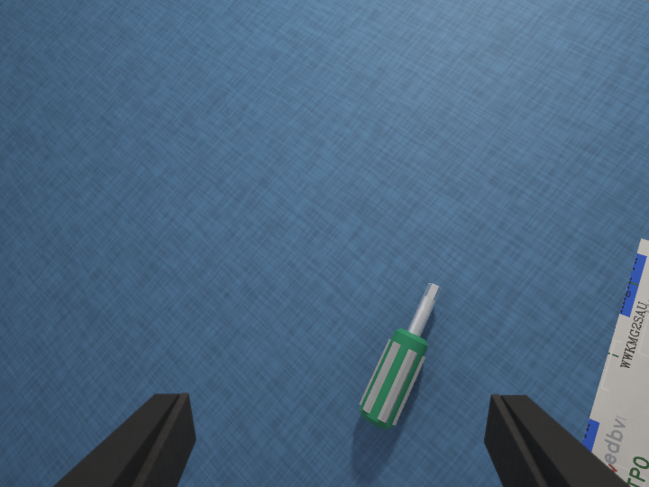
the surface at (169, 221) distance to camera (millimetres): 348
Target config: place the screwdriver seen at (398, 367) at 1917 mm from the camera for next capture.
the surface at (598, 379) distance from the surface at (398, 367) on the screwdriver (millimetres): 126
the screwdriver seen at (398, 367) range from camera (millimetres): 256
